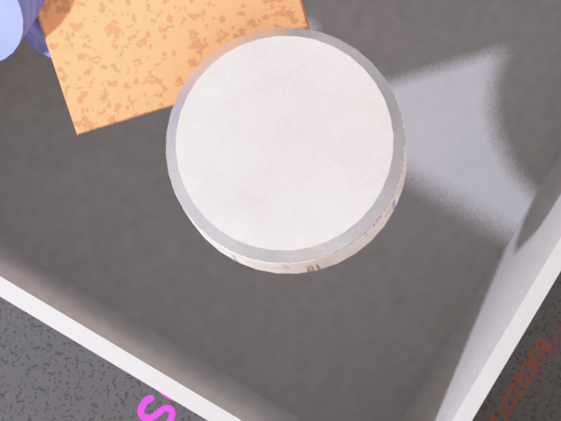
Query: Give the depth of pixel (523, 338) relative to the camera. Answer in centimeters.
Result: 111.8 centimeters
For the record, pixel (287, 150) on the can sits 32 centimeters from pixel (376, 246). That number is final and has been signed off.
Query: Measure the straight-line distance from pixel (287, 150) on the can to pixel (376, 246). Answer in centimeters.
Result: 32 centimeters
